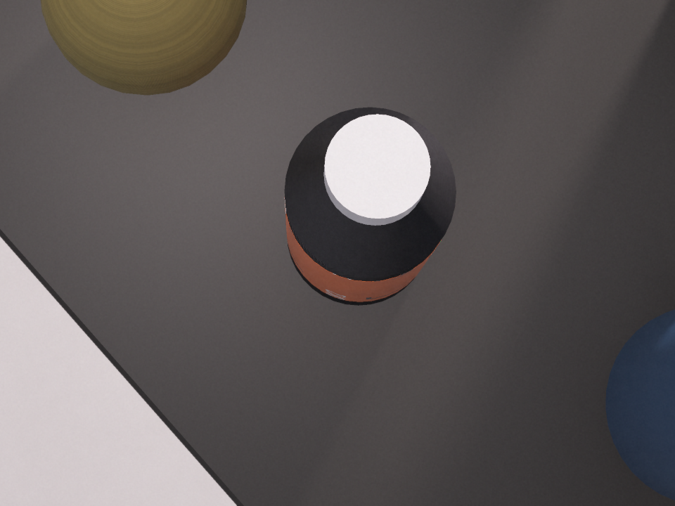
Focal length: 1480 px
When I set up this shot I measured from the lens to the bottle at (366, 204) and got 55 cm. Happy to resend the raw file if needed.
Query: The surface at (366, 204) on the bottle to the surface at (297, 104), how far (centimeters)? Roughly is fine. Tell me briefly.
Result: Straight line: 20 cm.
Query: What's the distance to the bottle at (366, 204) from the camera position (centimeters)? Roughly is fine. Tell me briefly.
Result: The answer is 55 cm.
